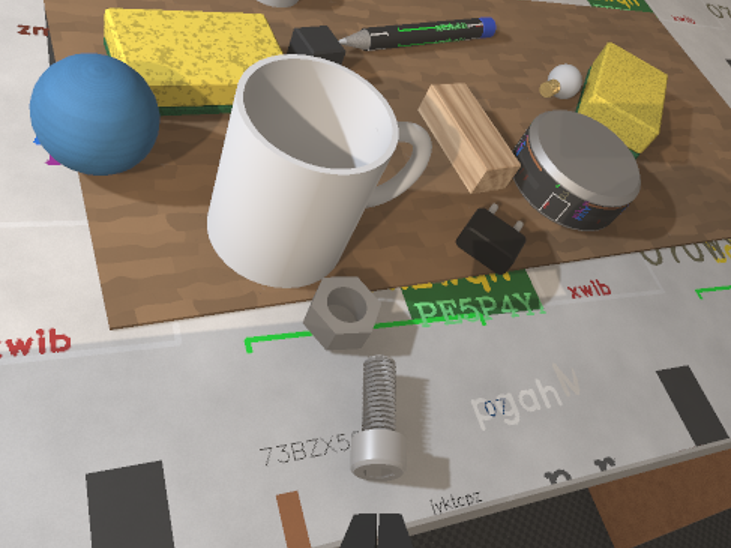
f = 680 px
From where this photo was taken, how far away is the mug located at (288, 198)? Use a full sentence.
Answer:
The mug located at (288, 198) sits 11.5 inches from the camera.
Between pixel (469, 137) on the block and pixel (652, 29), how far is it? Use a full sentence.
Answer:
In the real scene, pixel (469, 137) on the block and pixel (652, 29) are separated by 14.1 inches, point to point.
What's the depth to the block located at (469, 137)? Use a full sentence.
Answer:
The distance from the camera to the block located at (469, 137) is 16.8 inches.
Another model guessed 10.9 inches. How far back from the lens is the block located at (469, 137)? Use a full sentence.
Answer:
The distance between the lens and the block located at (469, 137) is 16.8 inches.
